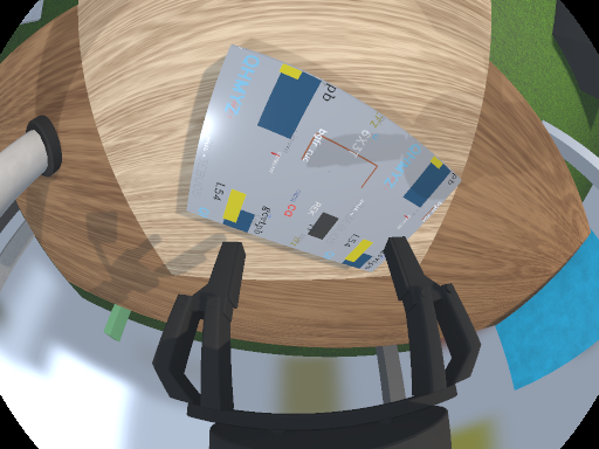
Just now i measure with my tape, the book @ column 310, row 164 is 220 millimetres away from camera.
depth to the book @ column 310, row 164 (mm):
220
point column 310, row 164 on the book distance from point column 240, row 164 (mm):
75
